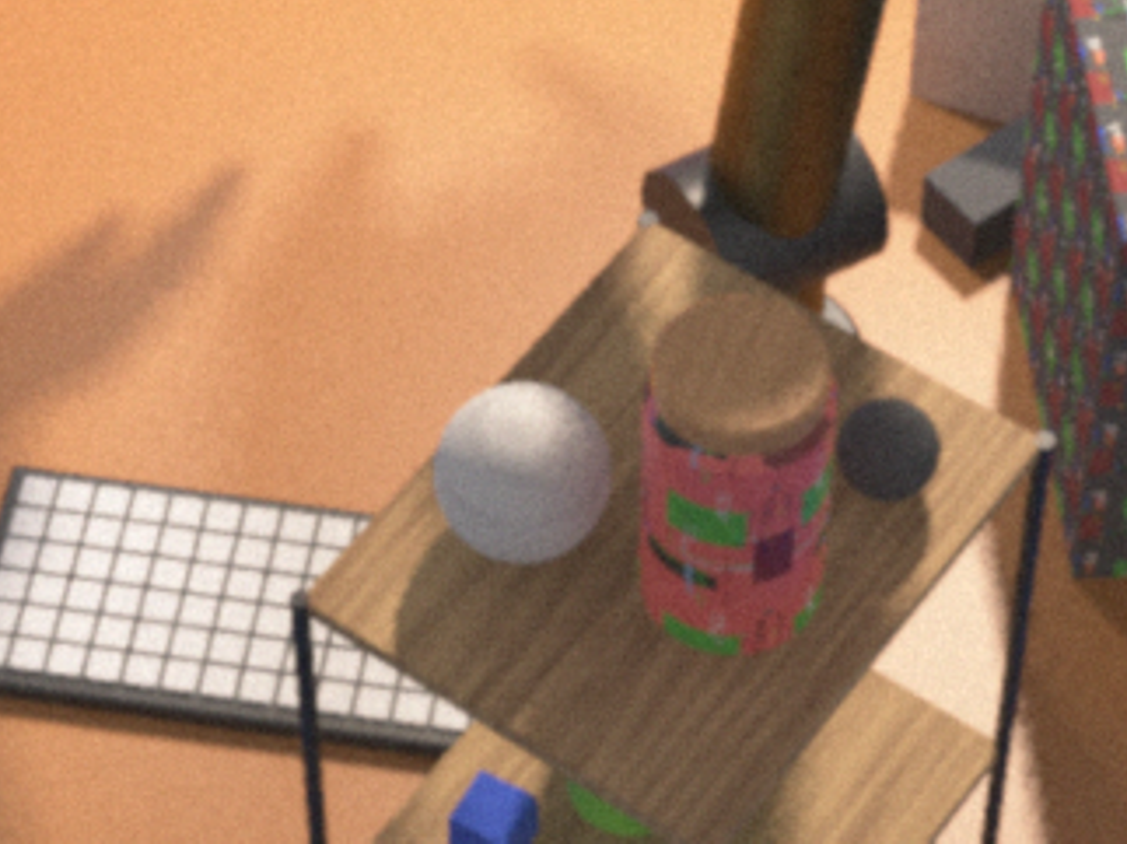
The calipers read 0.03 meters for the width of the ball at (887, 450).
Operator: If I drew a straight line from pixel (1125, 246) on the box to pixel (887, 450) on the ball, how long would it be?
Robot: Straight line: 0.29 meters.
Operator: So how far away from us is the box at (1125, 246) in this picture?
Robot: That's 1.56 meters.
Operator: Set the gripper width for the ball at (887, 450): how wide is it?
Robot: 0.03 meters
